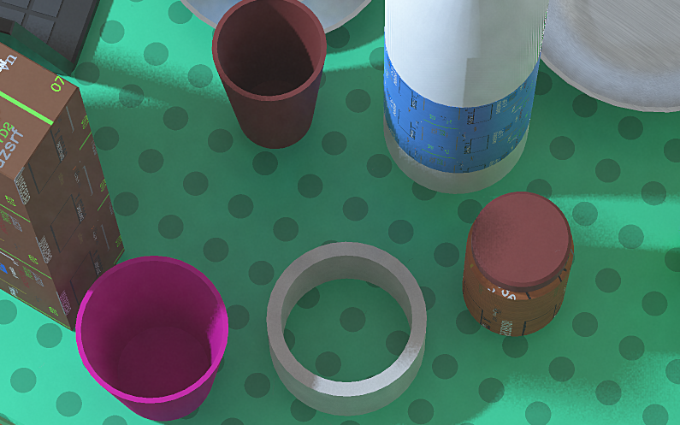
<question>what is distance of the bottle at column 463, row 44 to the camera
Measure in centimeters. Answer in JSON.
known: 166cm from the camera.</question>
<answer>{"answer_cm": 166}</answer>
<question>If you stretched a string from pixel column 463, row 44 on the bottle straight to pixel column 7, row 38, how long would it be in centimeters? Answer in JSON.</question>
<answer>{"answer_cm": 29}</answer>
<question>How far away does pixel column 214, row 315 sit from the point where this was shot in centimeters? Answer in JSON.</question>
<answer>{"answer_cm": 180}</answer>
